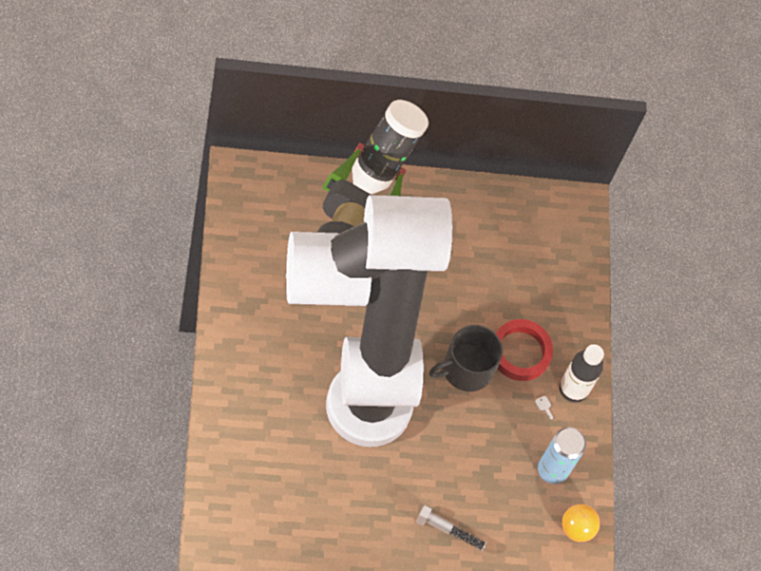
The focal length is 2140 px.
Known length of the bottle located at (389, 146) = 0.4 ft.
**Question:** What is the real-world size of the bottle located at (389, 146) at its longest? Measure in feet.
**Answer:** 0.4 ft

